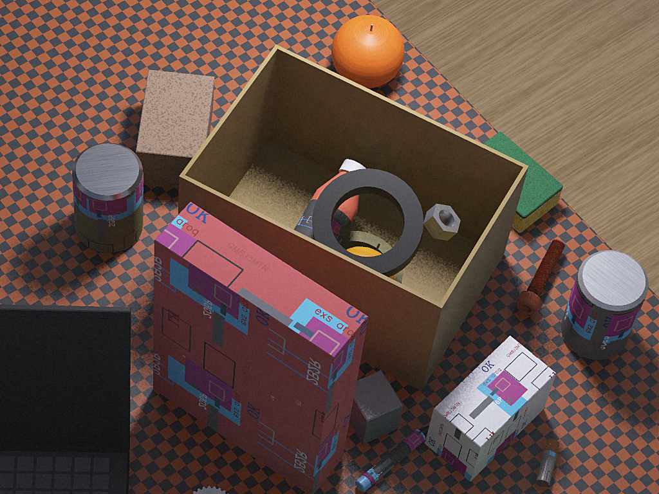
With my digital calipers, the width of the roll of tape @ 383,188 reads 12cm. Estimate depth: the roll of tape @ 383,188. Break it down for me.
True span = 12.0 cm (given)
Edge pixels: (322, 191), (420, 240)
Span in the image = sqrt((420 - 322)**2 + (240 - 191)**2) = 110 px
Focal length ~ 2010 px
Depth = focal length * true span / span in the image = 2010 * 12.0 / 110 = 219.3 cm
